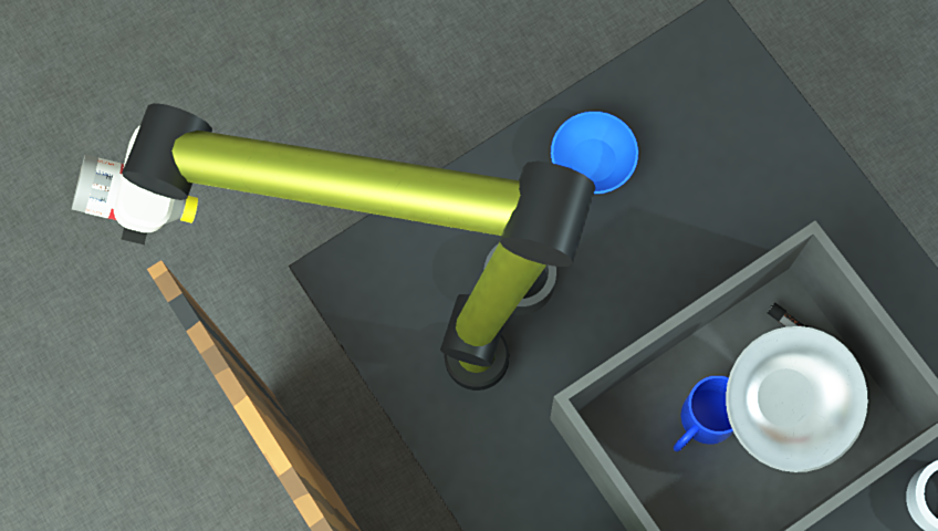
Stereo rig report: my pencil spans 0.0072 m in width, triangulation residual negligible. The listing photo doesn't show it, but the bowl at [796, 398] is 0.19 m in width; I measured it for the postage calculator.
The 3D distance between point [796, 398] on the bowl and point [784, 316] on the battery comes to 0.15 m.
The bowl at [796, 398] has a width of 0.19 m.
